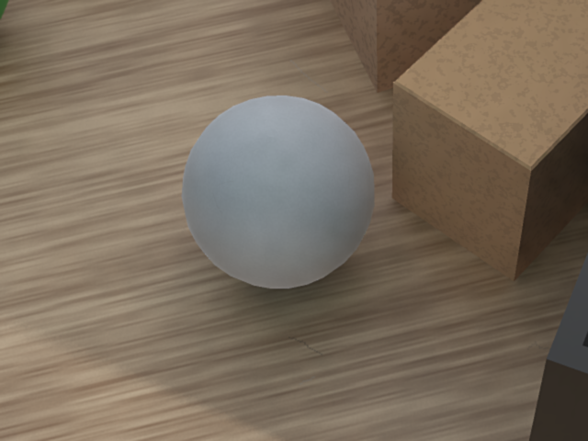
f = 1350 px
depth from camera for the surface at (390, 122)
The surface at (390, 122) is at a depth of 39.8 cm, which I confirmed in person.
Along the camera's viewing axis, the surface at (390, 122) is 39.8 cm out.
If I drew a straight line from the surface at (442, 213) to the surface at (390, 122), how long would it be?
Going straight from the surface at (442, 213) to the surface at (390, 122) covers 4.2 cm.
